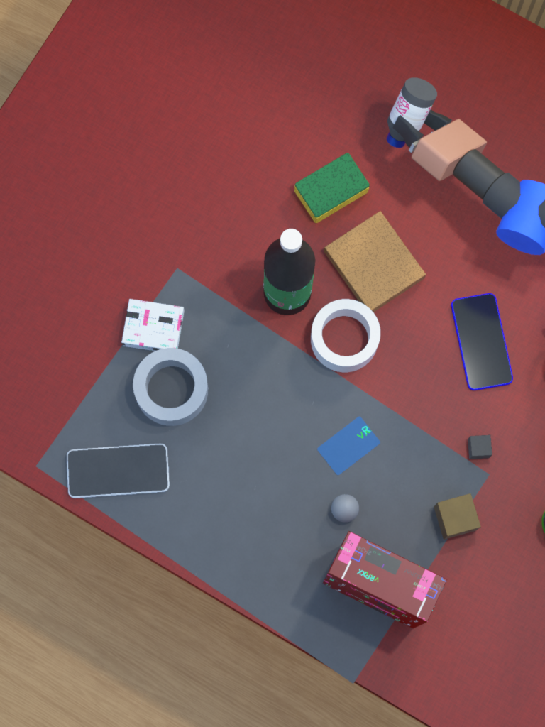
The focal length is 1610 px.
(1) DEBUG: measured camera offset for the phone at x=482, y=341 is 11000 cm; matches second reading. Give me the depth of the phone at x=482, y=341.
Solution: That 11000 cm doesn't fit this picture. I'd estimate 254 cm.
